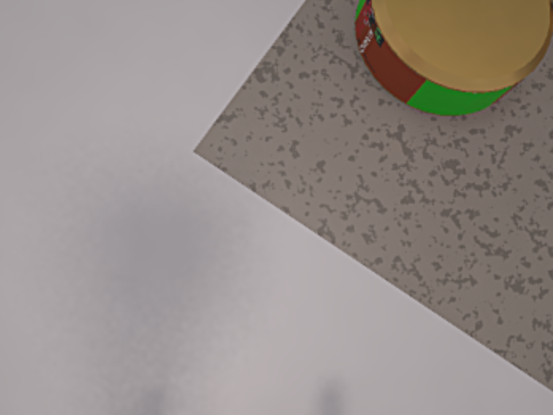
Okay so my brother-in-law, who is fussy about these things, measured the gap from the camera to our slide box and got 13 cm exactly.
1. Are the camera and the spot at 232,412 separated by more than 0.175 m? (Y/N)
Y
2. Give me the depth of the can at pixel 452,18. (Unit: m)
approximately 0.266 m
